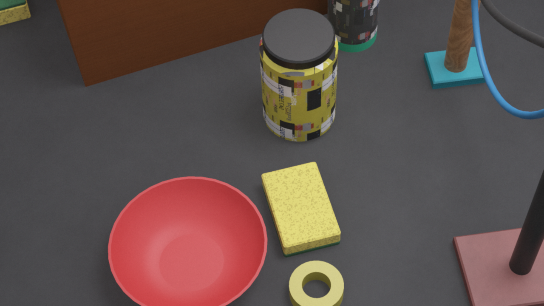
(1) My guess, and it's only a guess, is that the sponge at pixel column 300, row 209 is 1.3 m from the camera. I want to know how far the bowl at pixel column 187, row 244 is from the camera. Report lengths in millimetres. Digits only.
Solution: 1086
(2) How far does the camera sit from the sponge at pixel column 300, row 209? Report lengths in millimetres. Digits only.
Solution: 1082
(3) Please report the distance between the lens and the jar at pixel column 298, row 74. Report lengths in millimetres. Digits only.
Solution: 1058
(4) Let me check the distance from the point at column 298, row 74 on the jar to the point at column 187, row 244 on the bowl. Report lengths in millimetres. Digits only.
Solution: 232
